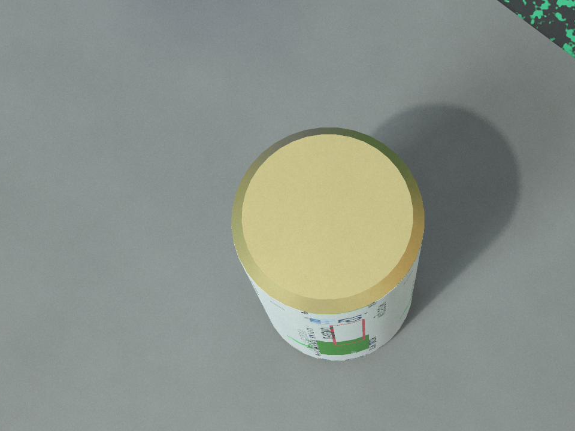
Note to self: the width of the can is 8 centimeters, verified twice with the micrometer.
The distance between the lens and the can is 46 centimeters.
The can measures 8 centimeters across.
